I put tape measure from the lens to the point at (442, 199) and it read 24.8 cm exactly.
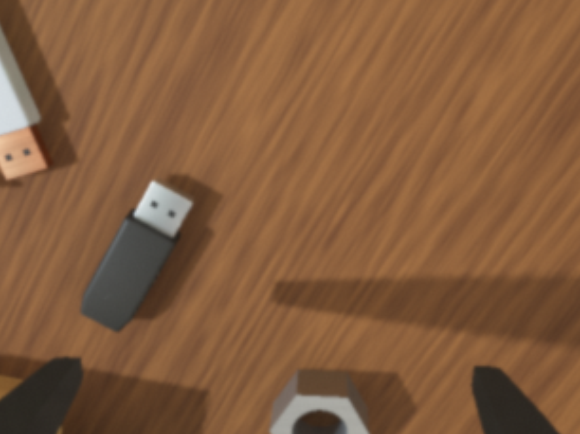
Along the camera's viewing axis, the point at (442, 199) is 24.8 cm out.
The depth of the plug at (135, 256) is 25 cm.
